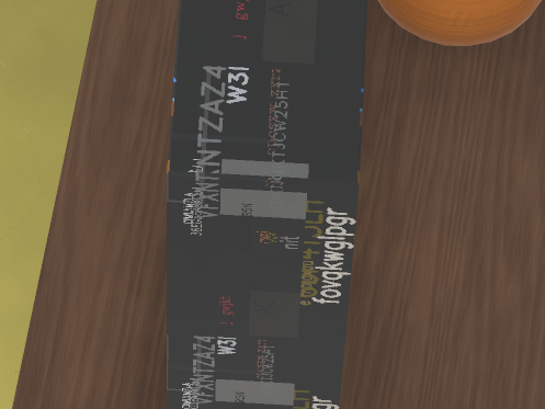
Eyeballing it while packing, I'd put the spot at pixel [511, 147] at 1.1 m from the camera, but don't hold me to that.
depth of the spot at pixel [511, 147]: 1.58 m
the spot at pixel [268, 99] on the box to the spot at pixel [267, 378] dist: 0.16 m
